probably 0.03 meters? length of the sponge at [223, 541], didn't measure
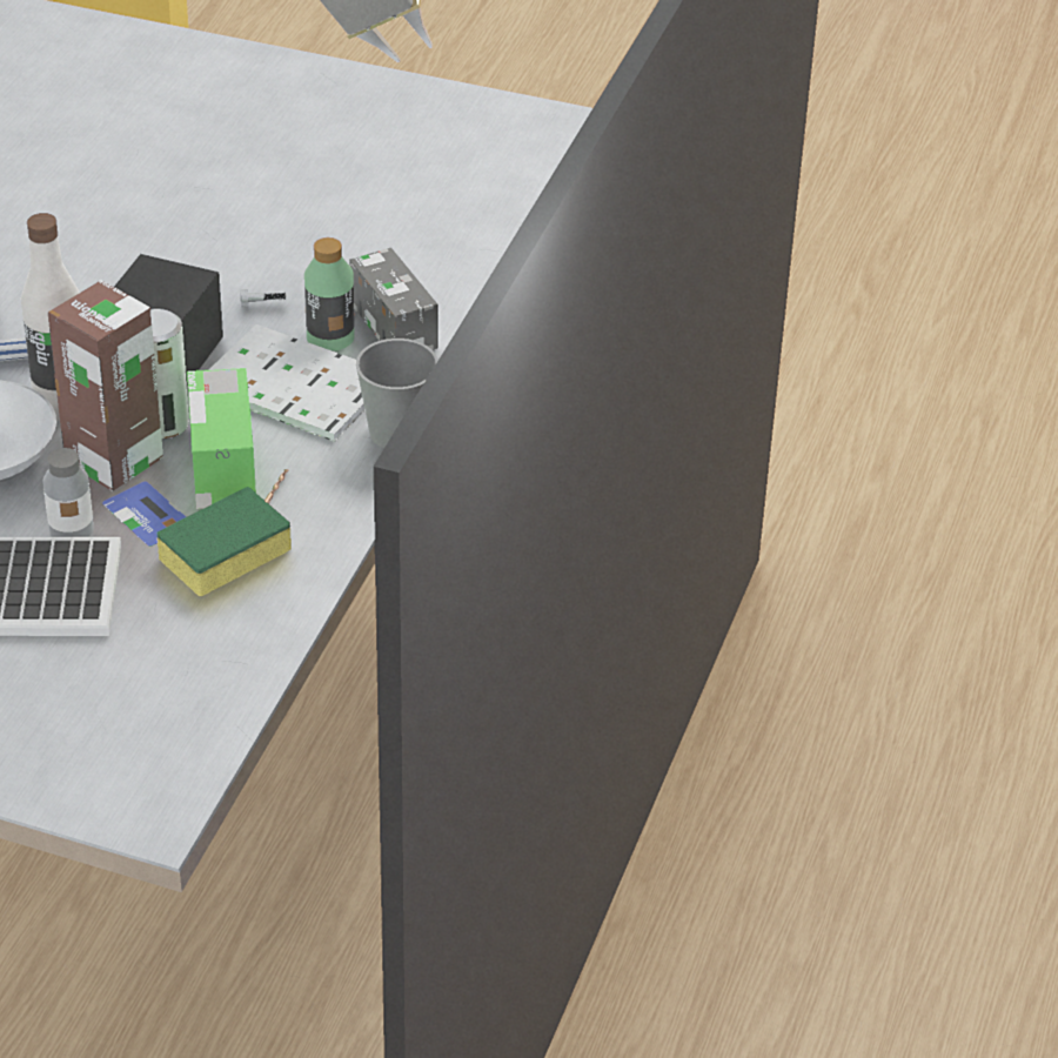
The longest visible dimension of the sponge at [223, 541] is 0.12 meters.
